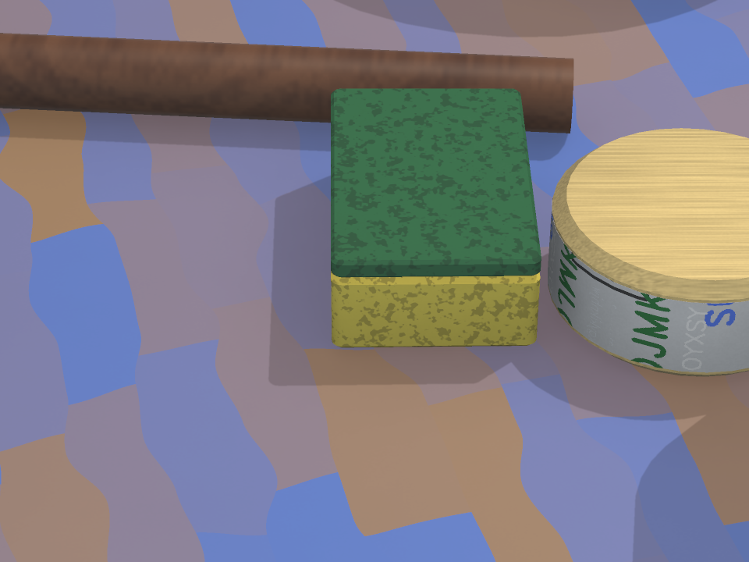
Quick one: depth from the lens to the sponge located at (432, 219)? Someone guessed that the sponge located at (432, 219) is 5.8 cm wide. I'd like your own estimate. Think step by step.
Actual span ≈ 5.9 cm
Edge pixels: (331, 217), (535, 217)
Span in pixels = 535 − 331 = 204 px
Focal length ≈ 2170 px
Distance = focal length × actual span / span in pixels = 2170 × 5.9 / 204 = 62.8 cm
